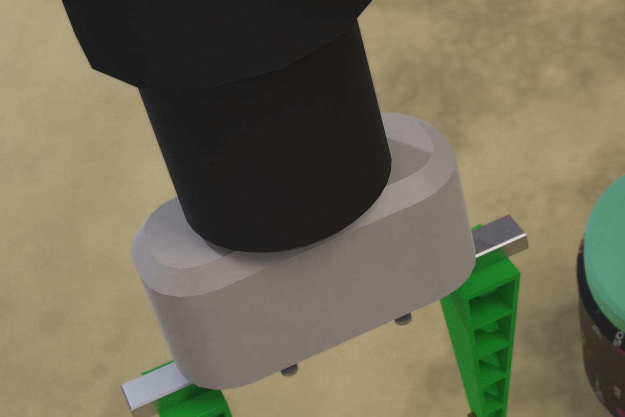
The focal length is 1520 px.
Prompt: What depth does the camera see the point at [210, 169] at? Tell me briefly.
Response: About 36 centimeters from the camera.

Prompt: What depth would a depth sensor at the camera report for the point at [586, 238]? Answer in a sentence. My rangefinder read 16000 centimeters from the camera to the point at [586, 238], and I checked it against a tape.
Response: About 55 centimeters, going by the photo. Is 16000 centimeters a typo?

